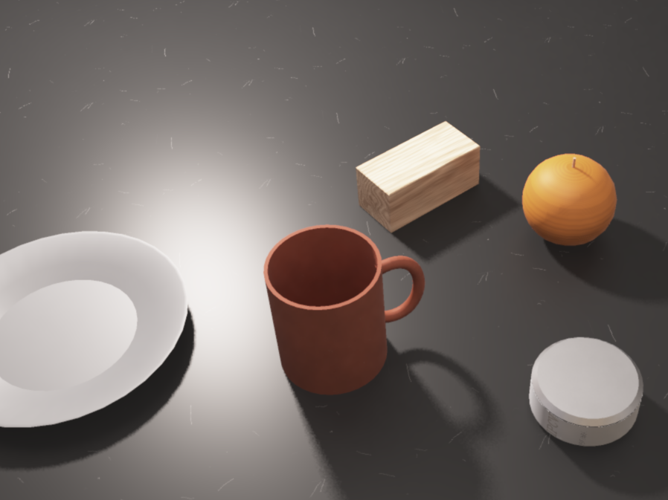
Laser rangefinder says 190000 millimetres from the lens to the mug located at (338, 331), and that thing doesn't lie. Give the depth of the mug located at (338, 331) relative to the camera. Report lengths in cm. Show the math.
190000 millimetres can't be right, so I'll go by the picture.
Physical size ≈ 10.8 cm
Edge pixels: (264, 276), (386, 338)
Size in pixels = √((386 − 264)² + (338 − 276)²) = 137 px
Focal length ≈ 950 px
Distance = focal length × physical size ÷ size in pixels = 950 × 10.8 ÷ 137 = 74.9 cm
